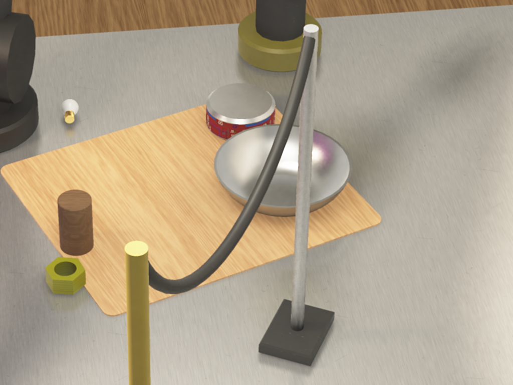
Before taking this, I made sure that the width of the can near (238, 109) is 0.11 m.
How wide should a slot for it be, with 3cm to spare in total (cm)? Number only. 14
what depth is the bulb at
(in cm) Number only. 284
